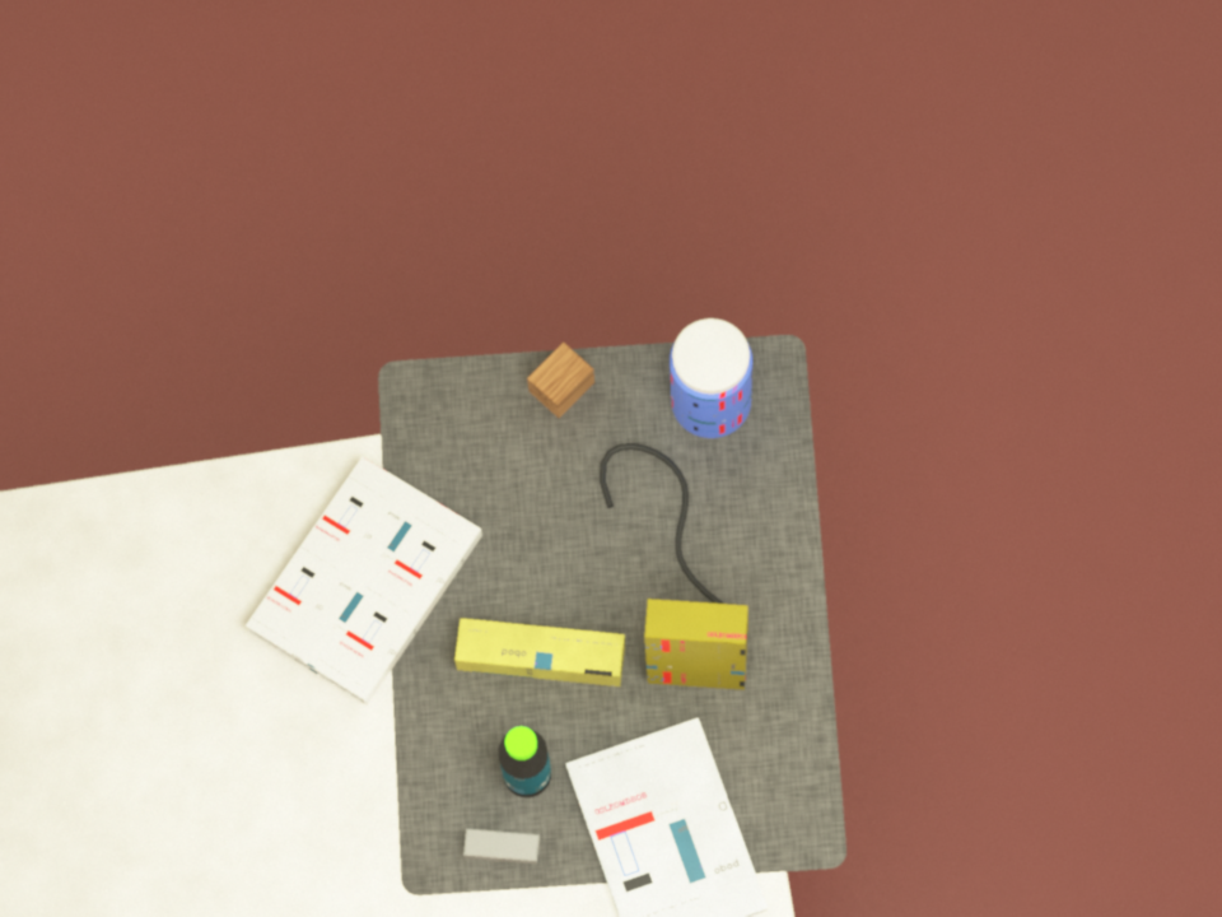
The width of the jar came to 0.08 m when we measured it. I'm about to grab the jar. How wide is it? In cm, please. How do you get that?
Actual size = 8.0 cm (given)
Answer: 8.0 cm
